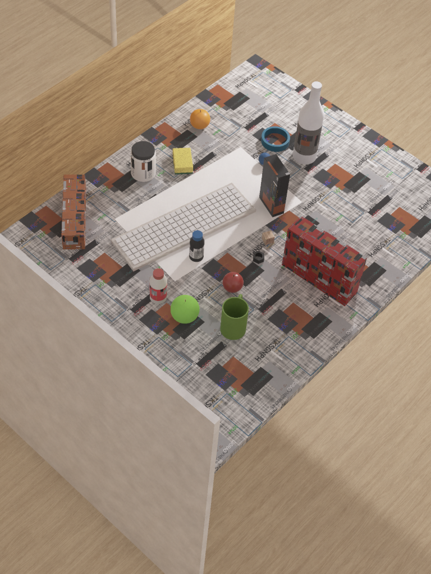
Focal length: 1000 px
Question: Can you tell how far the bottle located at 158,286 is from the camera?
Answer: 2.76 m

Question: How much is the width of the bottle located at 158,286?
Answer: 0.05 m

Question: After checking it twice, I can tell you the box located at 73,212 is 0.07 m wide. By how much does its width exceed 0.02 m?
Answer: 0.05 m

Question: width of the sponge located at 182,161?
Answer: 0.06 m

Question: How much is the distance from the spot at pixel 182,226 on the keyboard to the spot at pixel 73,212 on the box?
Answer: 0.34 m

